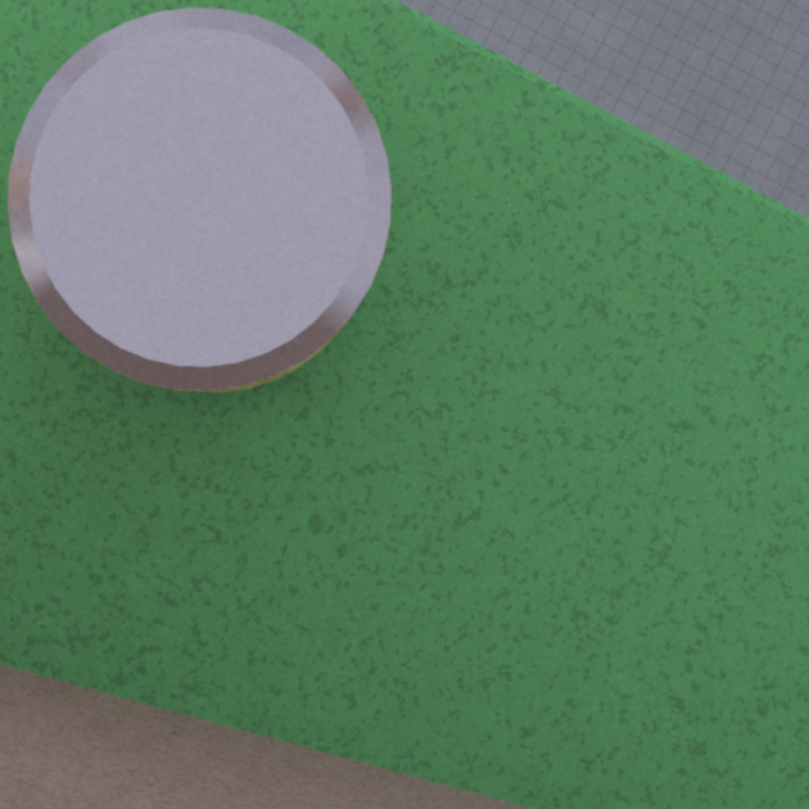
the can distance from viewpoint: 55.6 cm.
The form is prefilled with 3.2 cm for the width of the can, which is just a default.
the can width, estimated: 6.5 cm.
